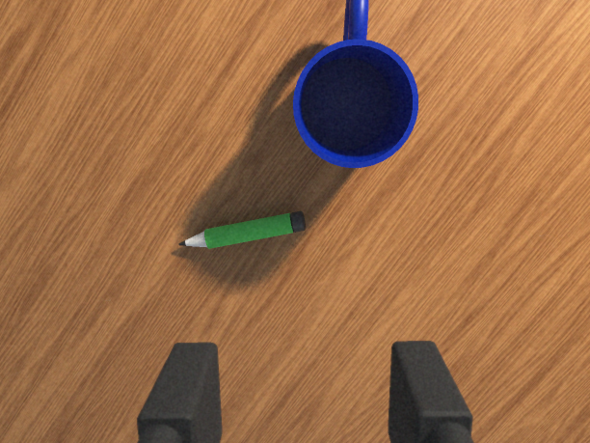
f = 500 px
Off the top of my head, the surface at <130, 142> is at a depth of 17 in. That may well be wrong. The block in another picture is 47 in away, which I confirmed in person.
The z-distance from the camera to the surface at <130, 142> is 13 in.
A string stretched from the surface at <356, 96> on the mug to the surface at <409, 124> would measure 3 in.
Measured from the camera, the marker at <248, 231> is 13 in away.
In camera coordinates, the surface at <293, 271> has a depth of 14 in.
